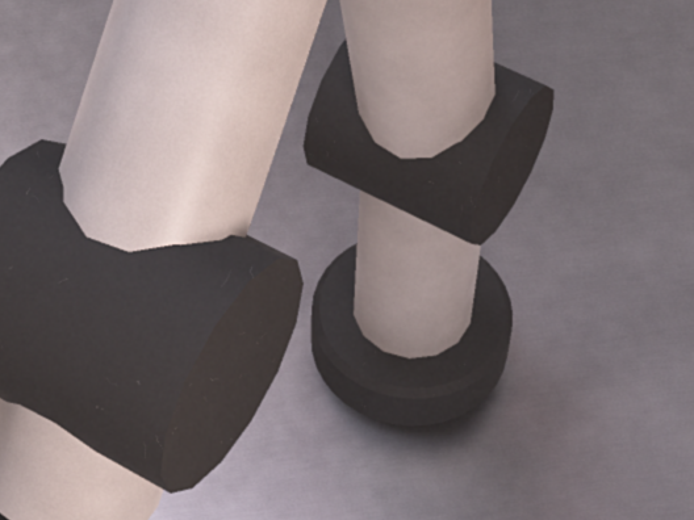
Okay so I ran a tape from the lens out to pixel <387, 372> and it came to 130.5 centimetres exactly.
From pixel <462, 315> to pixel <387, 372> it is 6.3 centimetres.
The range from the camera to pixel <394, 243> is 121.1 centimetres.
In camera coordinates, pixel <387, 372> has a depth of 130.5 centimetres.
